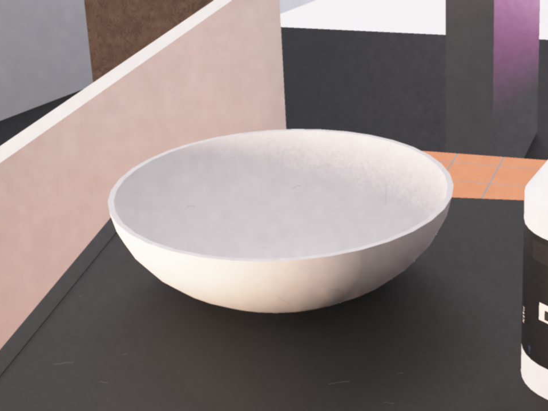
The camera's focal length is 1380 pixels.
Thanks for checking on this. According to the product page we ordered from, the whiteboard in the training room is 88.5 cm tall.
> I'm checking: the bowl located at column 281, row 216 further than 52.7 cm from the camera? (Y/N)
Y
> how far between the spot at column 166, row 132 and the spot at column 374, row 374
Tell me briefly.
approx 80.2 cm
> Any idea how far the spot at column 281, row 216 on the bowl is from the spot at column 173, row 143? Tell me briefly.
65.7 cm or so.
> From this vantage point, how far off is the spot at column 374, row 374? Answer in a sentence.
The spot at column 374, row 374 sits about 63.1 cm away.
